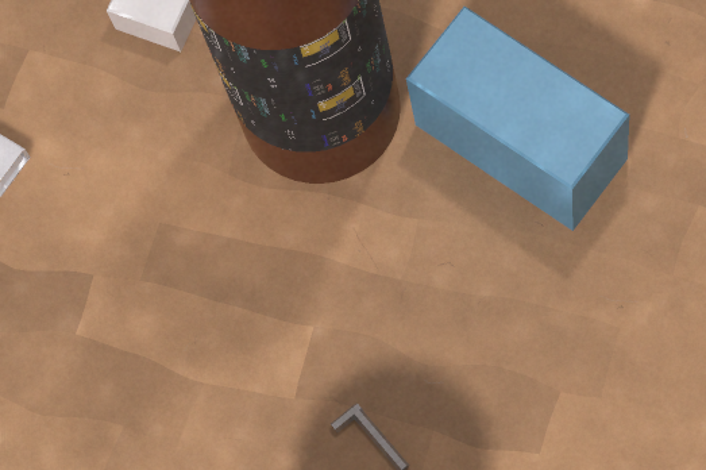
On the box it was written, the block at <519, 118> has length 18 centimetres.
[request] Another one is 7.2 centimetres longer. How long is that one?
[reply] 25.2 centimetres
